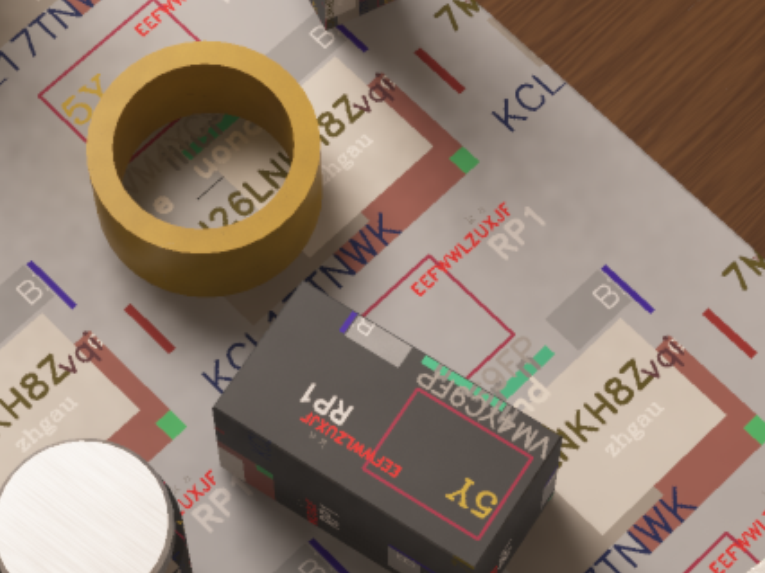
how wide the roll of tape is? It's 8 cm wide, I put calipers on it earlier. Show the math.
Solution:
Real size: about 8.0 cm, as given
So the width is 8.0 cm.
